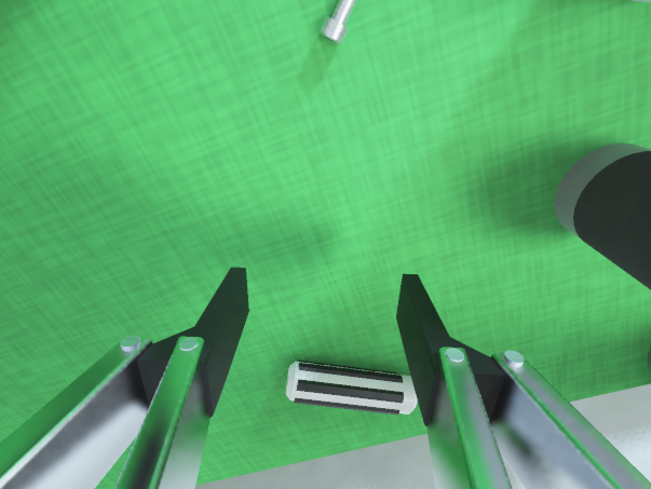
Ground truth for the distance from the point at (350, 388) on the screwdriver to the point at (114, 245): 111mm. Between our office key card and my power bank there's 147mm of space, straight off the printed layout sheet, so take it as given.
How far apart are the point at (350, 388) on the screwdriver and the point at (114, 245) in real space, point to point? 111mm
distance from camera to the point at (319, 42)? roughly 108mm
